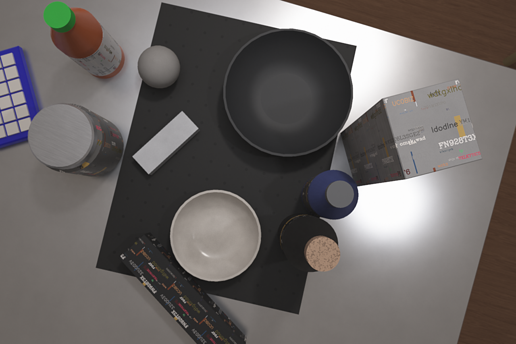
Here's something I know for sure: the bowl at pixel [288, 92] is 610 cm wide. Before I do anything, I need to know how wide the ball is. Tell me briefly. Something like 5.5 cm.
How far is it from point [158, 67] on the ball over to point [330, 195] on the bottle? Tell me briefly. ~28 cm
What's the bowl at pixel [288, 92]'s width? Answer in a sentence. It looks closer to 17.2 cm, so I'd double-check that 610 cm.
